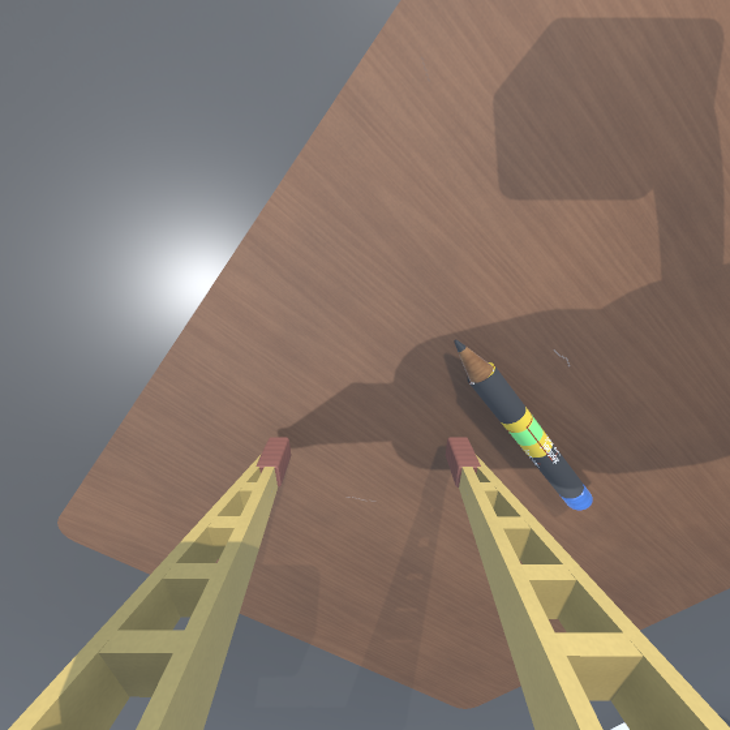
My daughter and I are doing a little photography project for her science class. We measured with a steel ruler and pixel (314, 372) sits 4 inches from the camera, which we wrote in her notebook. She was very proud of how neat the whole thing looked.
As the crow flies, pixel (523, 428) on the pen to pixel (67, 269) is 5.8 inches.
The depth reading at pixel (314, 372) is 4 inches.
